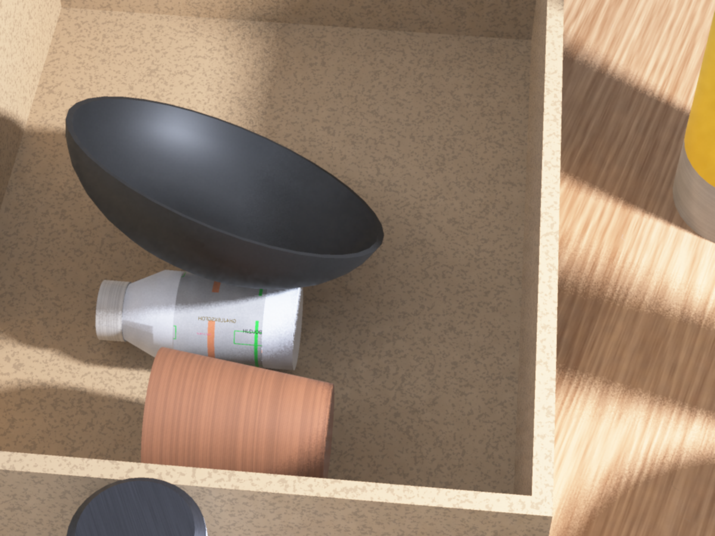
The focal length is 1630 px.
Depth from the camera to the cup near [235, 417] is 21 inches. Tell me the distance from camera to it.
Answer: 21 inches.
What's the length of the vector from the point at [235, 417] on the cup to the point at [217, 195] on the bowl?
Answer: 5 inches.
